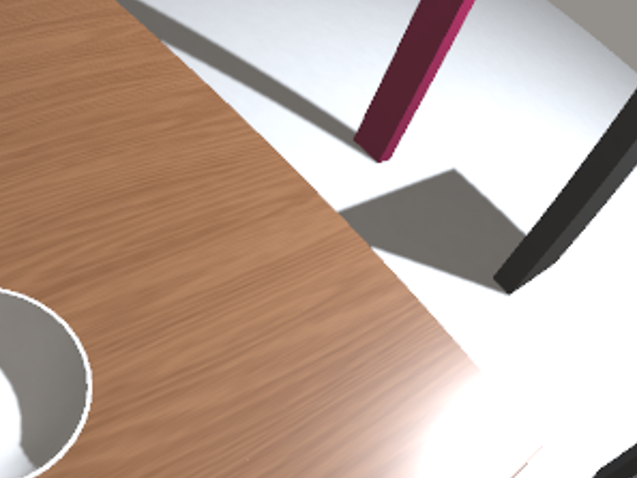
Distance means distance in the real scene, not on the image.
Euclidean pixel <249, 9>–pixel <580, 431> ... 196.8 cm
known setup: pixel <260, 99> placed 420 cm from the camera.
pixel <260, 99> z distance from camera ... 420 cm
